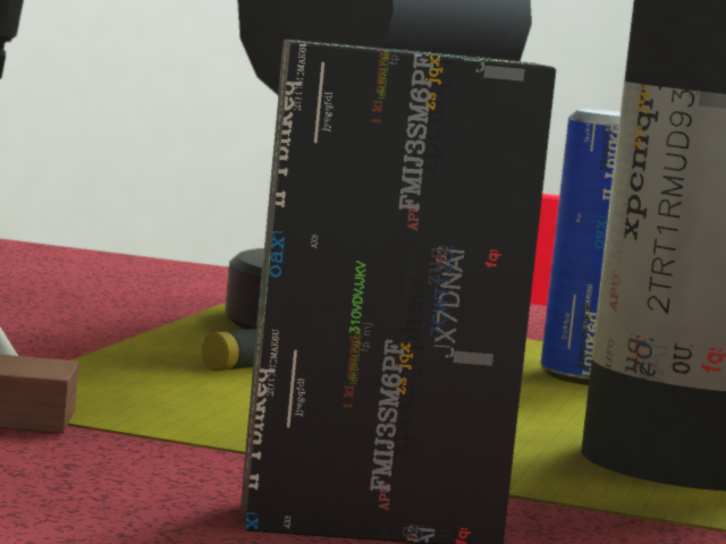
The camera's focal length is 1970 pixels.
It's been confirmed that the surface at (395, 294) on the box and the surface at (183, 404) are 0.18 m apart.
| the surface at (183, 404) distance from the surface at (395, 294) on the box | 0.18 m. |
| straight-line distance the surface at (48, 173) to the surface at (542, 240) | 1.38 m. |
